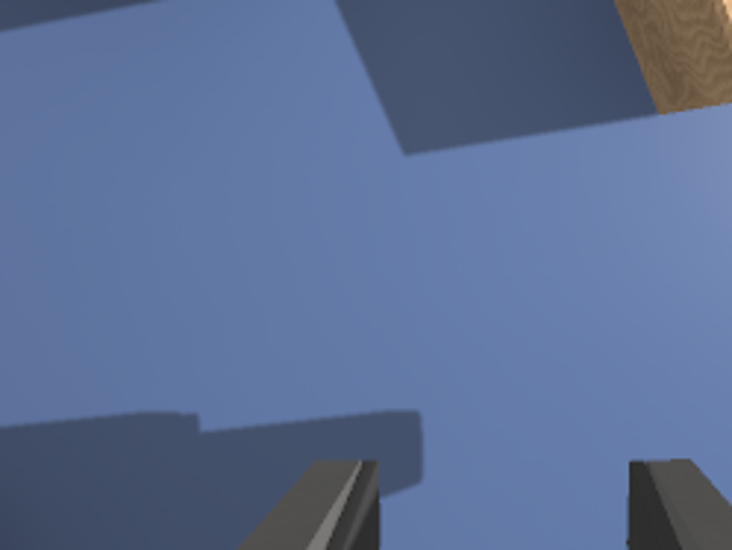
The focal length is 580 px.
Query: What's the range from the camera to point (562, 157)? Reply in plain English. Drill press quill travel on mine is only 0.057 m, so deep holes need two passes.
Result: Point (562, 157) sits about 0.11 m away.
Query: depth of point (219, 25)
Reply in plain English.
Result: Somewhere near 0.119 m.
